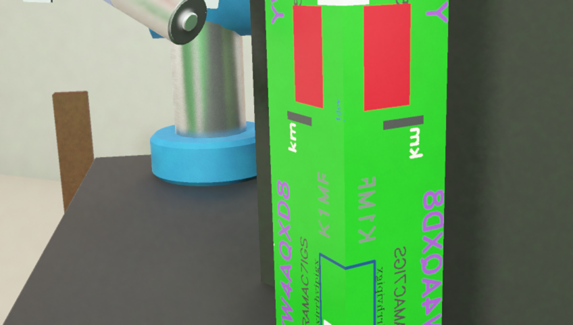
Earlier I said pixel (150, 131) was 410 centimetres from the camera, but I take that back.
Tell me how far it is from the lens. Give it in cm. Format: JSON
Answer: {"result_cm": 367.8}
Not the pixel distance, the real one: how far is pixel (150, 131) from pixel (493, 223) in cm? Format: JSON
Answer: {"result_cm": 346.1}
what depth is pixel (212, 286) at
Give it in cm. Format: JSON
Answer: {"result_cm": 40.8}
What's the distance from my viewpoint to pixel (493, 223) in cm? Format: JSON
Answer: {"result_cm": 30.2}
